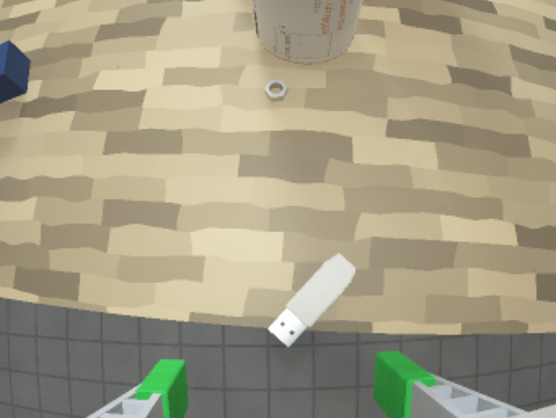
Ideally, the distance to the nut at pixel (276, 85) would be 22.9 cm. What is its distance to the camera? 18.8 cm
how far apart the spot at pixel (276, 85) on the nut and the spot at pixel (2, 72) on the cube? 15.2 cm
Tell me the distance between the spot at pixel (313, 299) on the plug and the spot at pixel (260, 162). 6.7 cm
